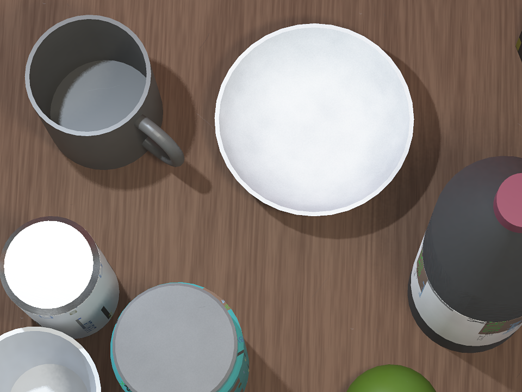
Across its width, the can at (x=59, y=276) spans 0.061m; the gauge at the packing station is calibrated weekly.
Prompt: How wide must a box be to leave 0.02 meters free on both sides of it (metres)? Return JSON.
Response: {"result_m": 0.101}

